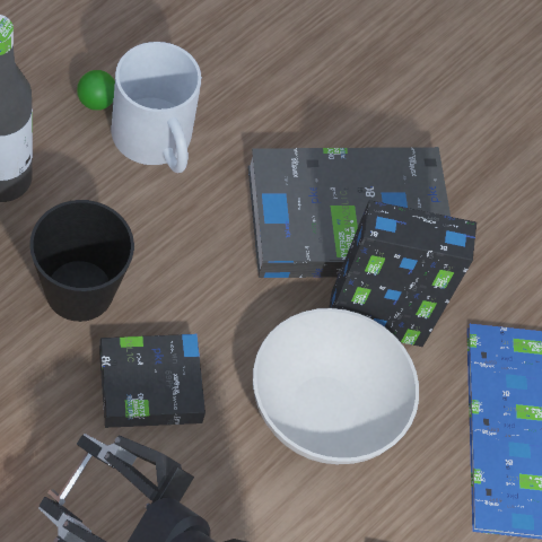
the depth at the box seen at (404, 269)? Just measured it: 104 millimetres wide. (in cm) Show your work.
True size = 10.4 cm (your figure)
Edge pixels: (350, 245), (455, 289)
Apparent size = √((455 − 350)² + (289 − 245)²) = 114 px
Focal length ≈ 1400 px
Distance from the camera = focal length × true size ÷ apparent size = 1400 × 10.4 ÷ 114 = 127.7 cm
